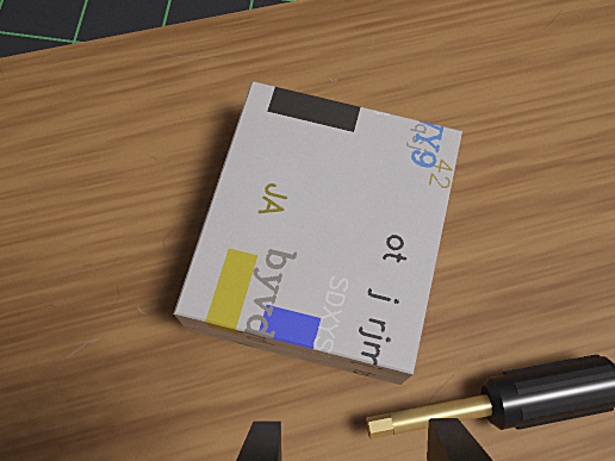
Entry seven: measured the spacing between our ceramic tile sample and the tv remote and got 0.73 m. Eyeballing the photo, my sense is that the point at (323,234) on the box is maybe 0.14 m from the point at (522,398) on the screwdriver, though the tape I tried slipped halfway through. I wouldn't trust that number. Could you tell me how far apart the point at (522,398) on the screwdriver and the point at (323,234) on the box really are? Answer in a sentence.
Measured in 3D, the distance from the point at (522,398) on the screwdriver to the point at (323,234) on the box is 0.105 m.
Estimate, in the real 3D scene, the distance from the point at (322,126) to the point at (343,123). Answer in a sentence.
The segment joining the point at (322,126) and the point at (343,123) has a length of 0.01 m.
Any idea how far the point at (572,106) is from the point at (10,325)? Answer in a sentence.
The vector from the point at (572,106) to the point at (10,325) has a length of 0.292 m.
